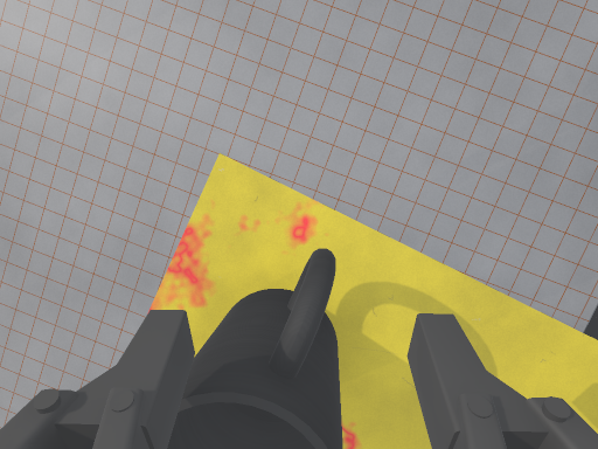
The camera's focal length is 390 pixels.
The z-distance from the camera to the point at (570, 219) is 19.4 centimetres.
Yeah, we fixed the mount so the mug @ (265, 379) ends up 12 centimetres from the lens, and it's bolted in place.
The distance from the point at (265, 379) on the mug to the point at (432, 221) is 12.7 centimetres.
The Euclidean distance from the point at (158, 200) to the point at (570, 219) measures 21.7 centimetres.
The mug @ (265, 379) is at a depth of 12 centimetres.
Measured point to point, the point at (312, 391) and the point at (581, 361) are 16.6 centimetres apart.
